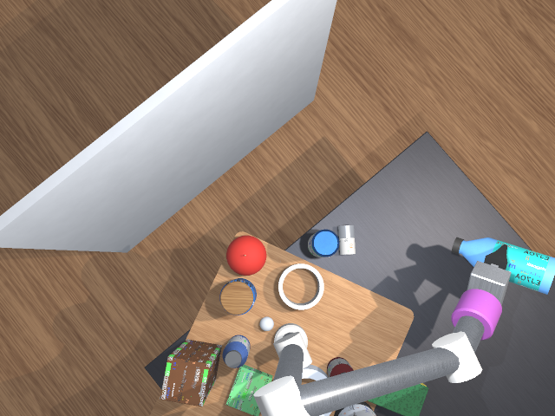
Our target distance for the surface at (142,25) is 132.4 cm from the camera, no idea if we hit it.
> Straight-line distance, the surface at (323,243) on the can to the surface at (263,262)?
approximately 14.5 cm
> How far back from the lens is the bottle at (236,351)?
approximately 95.2 cm
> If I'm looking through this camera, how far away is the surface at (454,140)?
approximately 175.4 cm
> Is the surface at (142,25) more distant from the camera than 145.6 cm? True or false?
true
